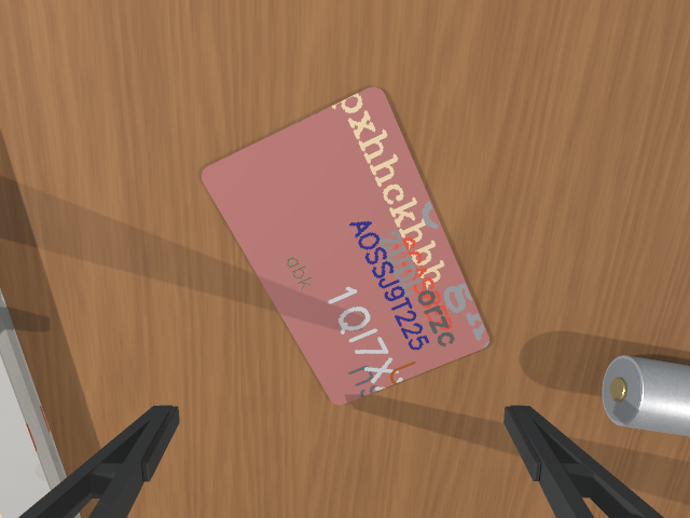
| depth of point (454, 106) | 15 cm. |
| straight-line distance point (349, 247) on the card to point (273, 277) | 2.4 cm. |
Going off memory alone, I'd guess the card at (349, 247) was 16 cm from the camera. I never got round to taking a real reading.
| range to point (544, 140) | 15.4 cm. |
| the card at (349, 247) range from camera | 16.4 cm. |
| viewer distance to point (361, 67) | 14.6 cm. |
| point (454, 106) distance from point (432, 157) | 1.4 cm. |
